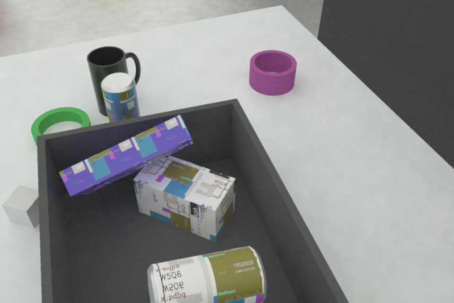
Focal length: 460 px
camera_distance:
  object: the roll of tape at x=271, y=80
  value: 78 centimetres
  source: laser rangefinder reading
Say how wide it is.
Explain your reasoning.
Distance = 78.0 cm (as stated)
Edge pixels: (249, 71), (295, 74)
Size in the image = √((295 - 249)² + (74 - 71)²) = 46 px
Physical size = distance × size in the image / focal length = 78.0 × 46 / 460 = 7.8 cm
